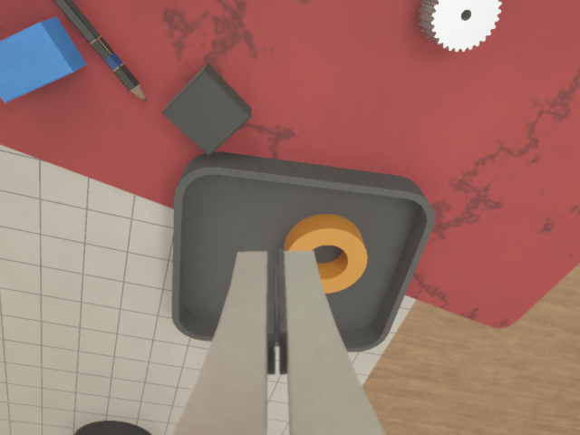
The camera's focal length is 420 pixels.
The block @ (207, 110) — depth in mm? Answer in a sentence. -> The scene depth at the block @ (207, 110) is 240 millimeters.
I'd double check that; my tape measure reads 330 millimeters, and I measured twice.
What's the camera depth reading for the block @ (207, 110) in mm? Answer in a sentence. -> The block @ (207, 110) sits 330 millimeters from the camera.
